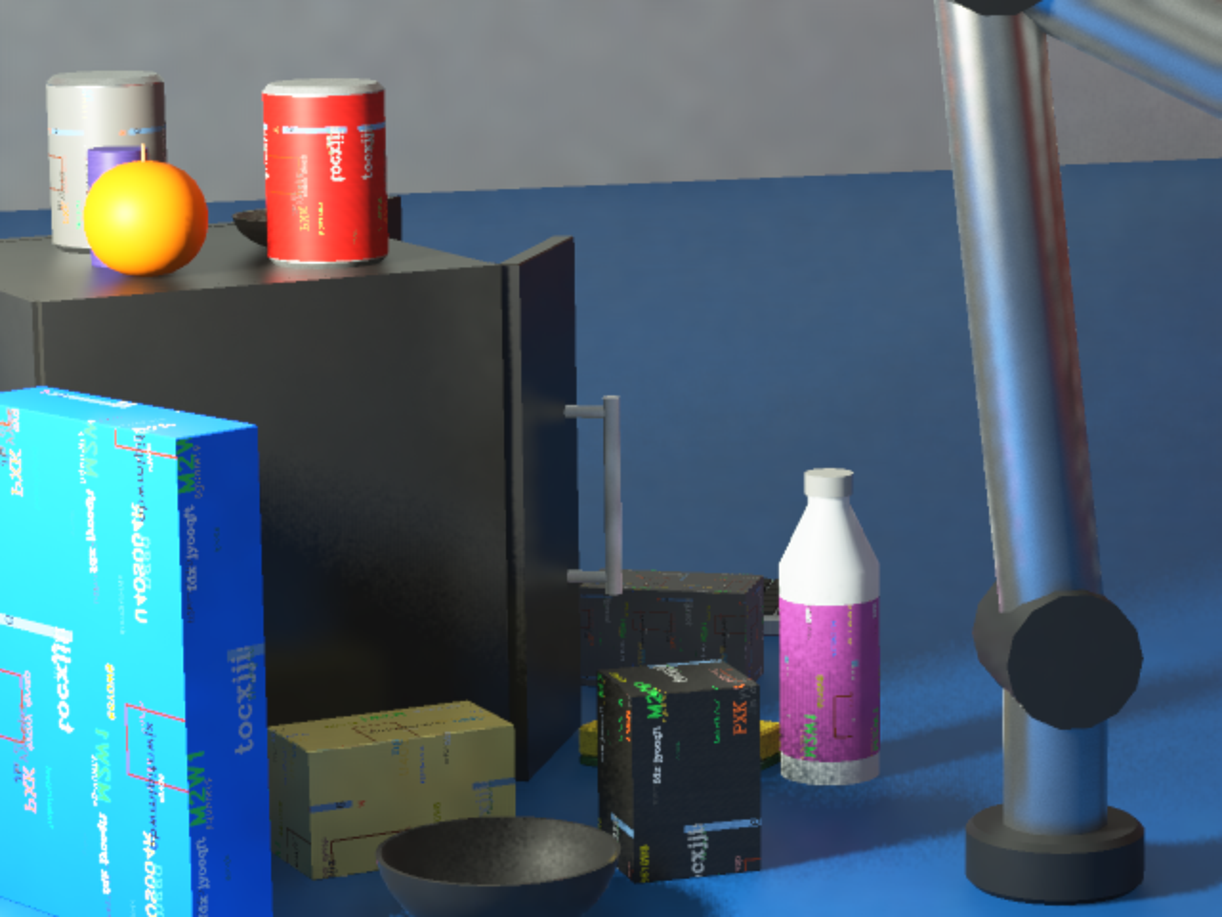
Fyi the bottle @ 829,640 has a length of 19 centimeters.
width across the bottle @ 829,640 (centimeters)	6
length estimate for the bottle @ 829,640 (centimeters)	19
